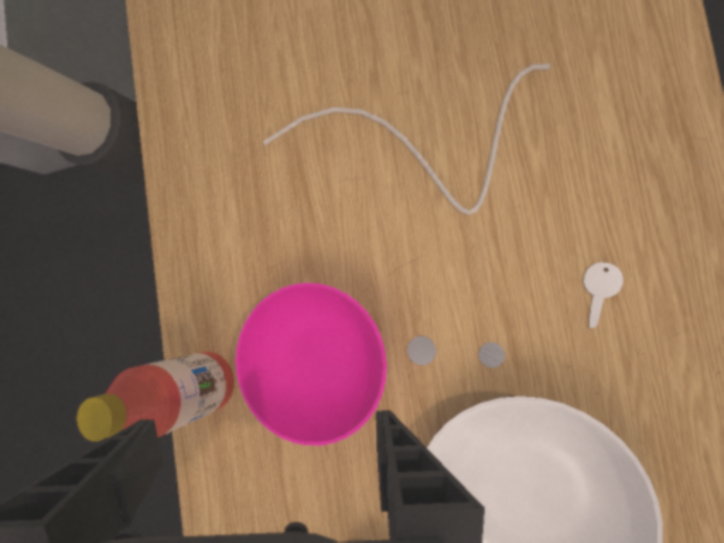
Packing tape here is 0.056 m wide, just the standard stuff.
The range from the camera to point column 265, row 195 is 0.425 m.
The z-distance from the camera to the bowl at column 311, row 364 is 0.4 m.
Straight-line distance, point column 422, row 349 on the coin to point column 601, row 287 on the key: 0.151 m.
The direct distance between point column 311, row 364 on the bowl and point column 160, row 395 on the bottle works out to 0.127 m.
